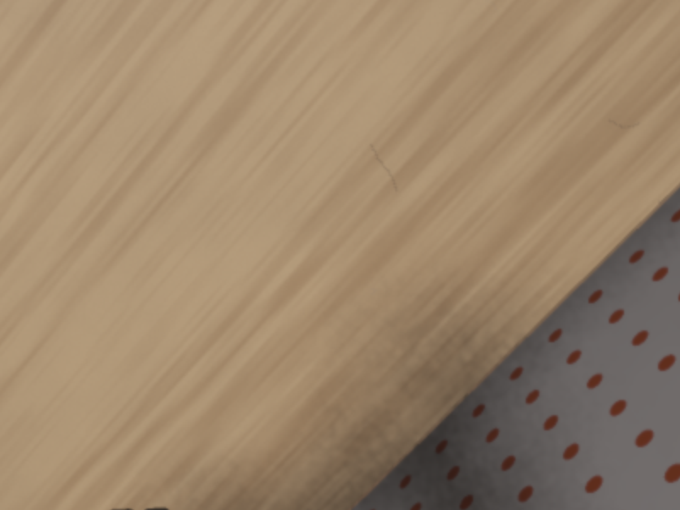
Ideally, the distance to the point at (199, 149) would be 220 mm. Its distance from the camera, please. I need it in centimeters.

26 cm

